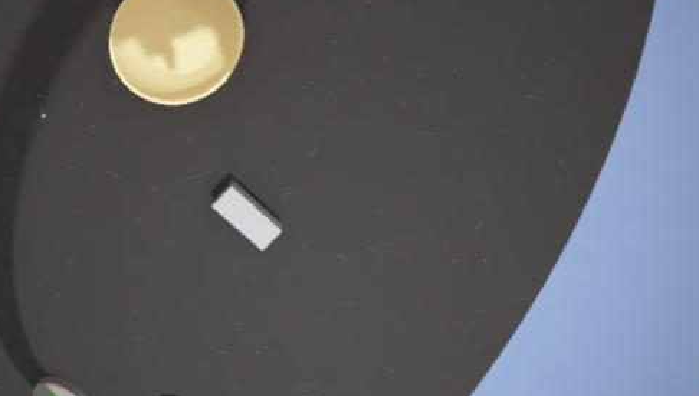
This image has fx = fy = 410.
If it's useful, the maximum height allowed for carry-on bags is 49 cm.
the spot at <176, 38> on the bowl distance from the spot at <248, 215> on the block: 19.4 cm
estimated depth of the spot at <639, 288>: 185.5 cm
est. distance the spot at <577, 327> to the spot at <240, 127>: 202.3 cm
